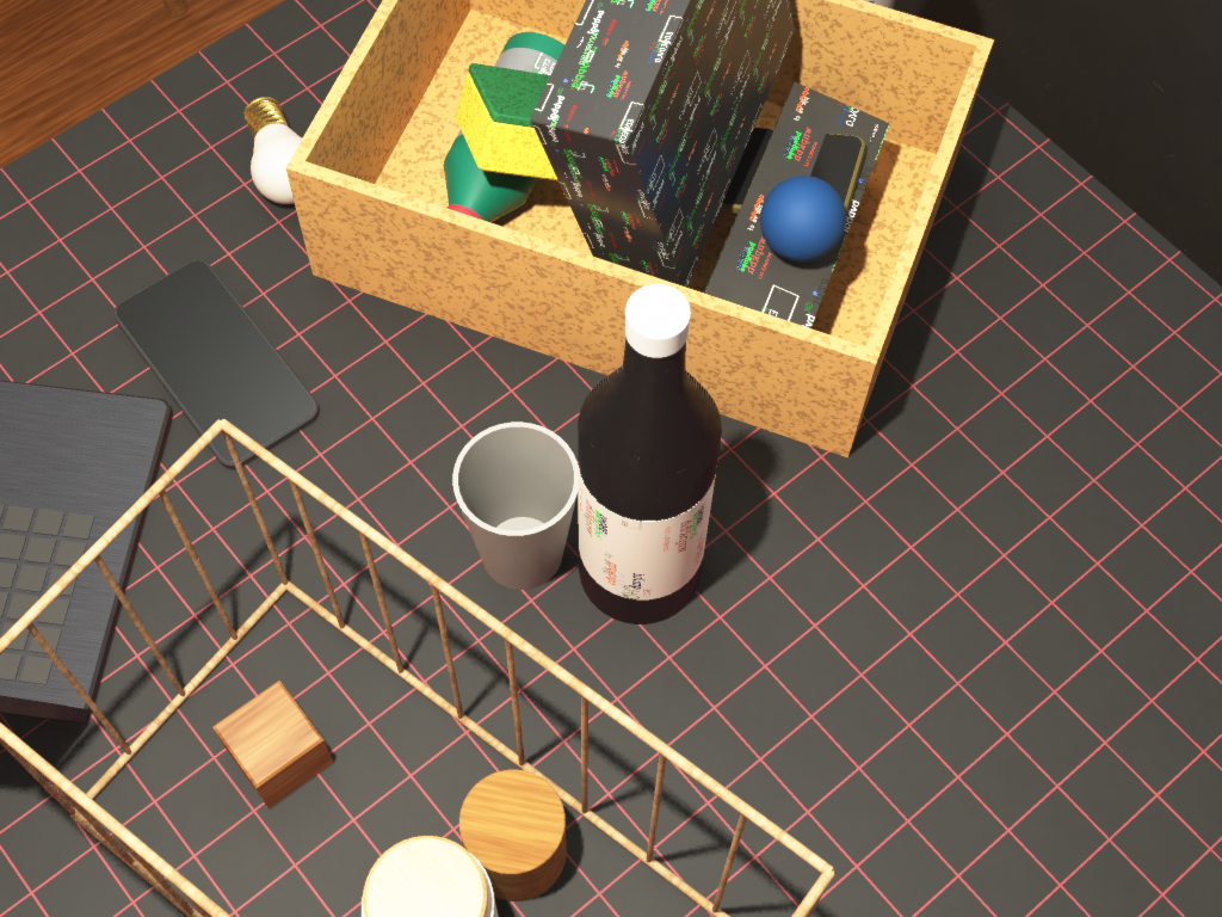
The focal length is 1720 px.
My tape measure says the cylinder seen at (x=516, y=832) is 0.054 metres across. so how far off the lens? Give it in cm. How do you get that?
Physical size ≈ 5.4 cm (your figure)
Edges: (476, 858), (561, 805)
Size in pixels = √((561 − 476)² + (858 − 805)²) = 100 px
Depth = focal length × physical size ÷ size in pixels = 1720 × 5.4 ÷ 100 = 92.9 cm
